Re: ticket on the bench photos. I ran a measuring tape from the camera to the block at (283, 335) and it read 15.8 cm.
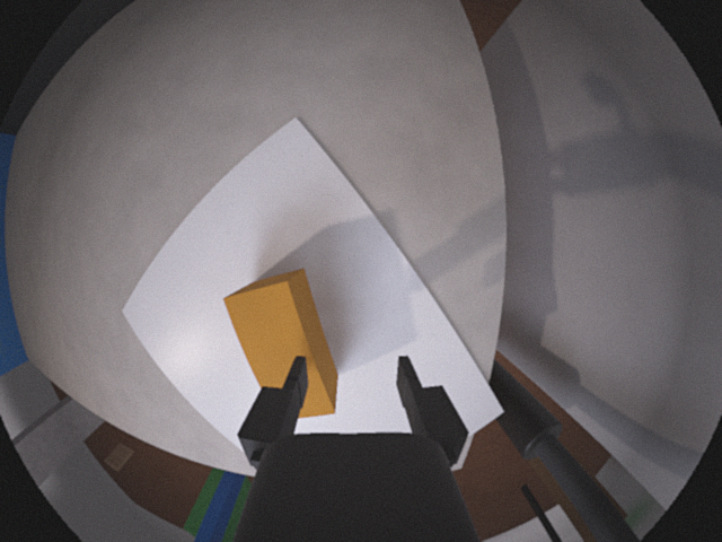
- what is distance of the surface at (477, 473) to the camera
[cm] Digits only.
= 119.6
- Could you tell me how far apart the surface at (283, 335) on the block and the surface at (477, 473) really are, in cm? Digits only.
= 201.3
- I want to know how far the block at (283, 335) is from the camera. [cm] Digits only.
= 15.8
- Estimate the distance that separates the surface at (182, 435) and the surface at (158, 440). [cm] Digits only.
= 10.1
